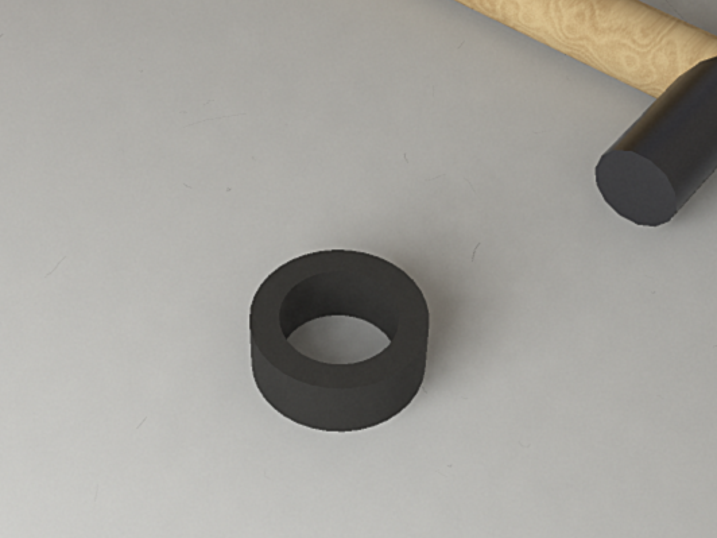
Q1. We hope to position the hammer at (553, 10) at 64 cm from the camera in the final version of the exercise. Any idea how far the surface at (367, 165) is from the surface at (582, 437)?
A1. Close to 11.5 cm.

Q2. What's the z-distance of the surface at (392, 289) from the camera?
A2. 42.4 cm from the camera.

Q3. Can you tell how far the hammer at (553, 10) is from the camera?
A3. 50 cm from the camera.

